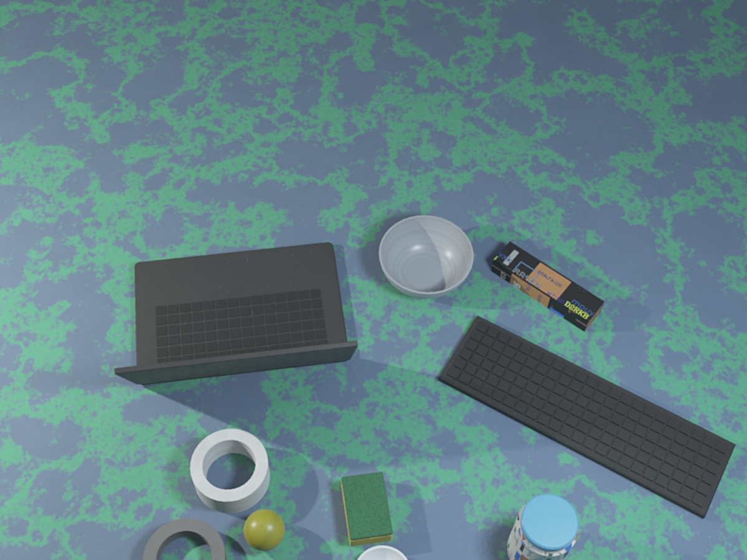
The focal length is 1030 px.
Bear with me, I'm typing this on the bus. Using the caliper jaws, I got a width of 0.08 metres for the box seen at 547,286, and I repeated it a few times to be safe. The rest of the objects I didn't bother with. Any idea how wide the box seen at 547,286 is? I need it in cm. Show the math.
Real size ~ 8.0 cm (your figure)
So the width is 8.0 cm.
